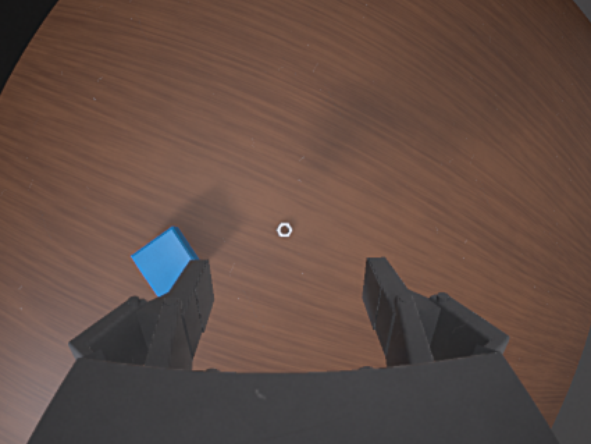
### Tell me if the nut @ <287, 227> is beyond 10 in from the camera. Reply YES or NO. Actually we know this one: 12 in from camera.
YES.

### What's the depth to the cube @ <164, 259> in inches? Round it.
9 in.

